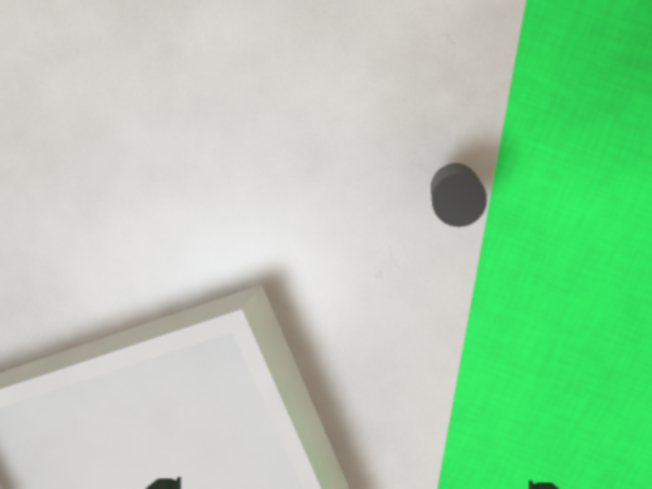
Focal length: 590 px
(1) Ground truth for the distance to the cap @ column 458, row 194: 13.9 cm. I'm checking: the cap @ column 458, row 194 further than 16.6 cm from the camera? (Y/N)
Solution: N
